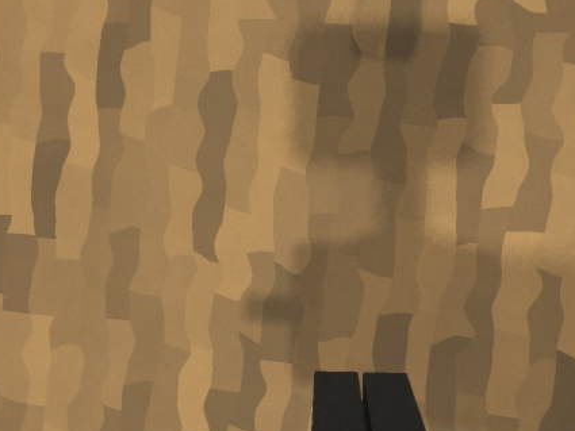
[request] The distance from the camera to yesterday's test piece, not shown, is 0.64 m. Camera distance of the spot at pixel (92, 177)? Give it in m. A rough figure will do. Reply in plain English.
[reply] The spot at pixel (92, 177) has a depth from the camera of 0.29 m.
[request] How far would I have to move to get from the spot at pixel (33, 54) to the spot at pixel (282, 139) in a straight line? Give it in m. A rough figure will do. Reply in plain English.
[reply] Between the spot at pixel (33, 54) and the spot at pixel (282, 139), the distance is 0.12 m.
